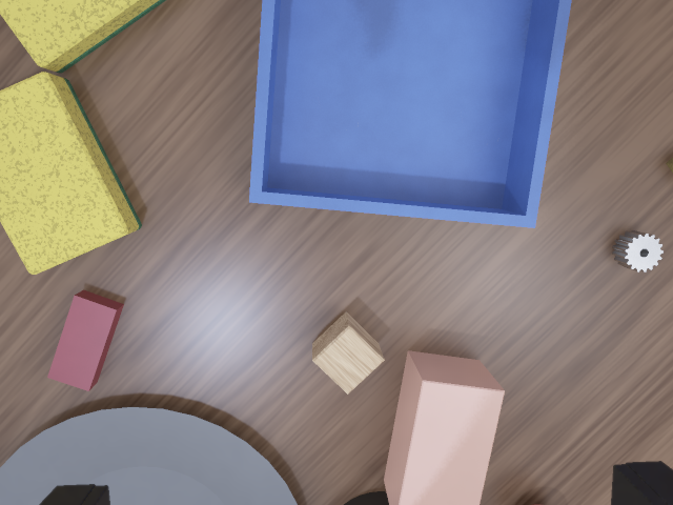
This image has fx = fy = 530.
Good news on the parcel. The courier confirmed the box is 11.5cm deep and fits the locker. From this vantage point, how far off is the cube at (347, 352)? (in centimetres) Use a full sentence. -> The z-distance from the camera to the cube at (347, 352) is 36.8cm.
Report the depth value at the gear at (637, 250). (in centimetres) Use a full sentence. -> Along the camera's viewing axis, the gear at (637, 250) is 38.4cm out.
